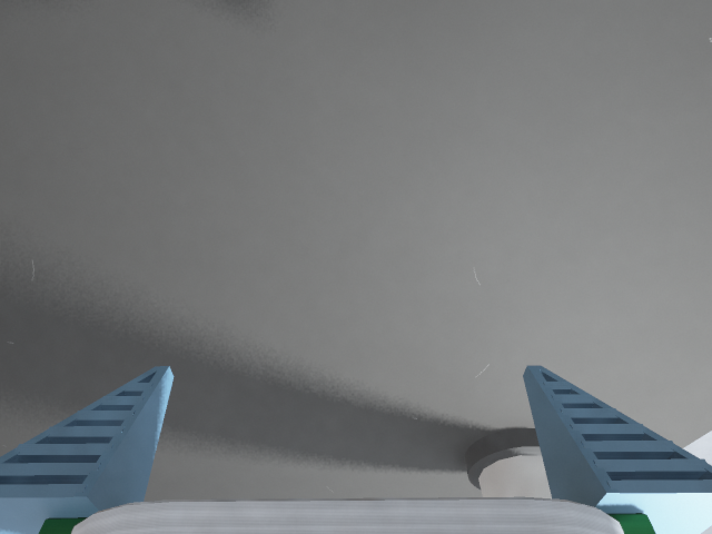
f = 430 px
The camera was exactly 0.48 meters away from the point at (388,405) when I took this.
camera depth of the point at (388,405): 0.48 meters.
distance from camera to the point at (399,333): 0.405 meters.
